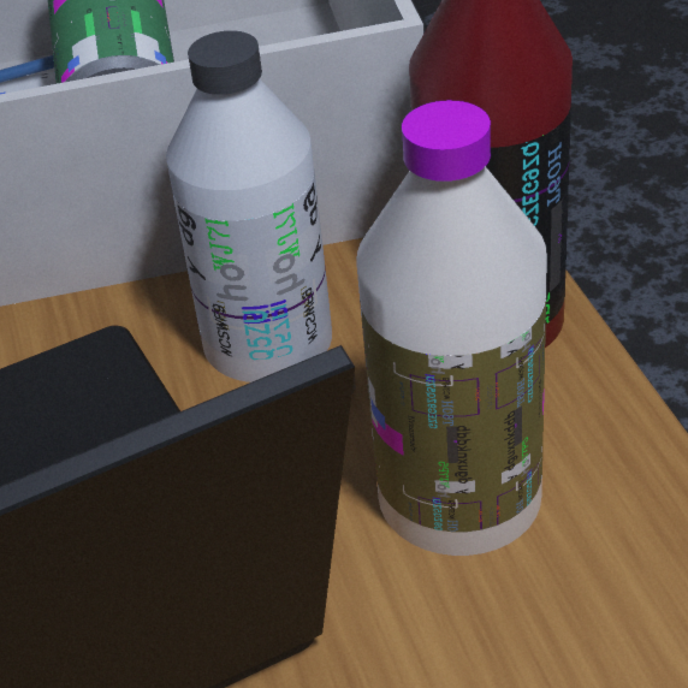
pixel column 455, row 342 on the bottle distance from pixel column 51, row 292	29.8 centimetres
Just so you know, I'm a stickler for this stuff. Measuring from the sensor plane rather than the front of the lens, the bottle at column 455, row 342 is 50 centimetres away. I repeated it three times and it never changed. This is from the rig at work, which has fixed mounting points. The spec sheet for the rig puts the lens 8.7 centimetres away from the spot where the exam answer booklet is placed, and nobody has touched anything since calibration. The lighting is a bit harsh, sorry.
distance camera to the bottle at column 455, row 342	50 centimetres
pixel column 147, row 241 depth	71.5 centimetres
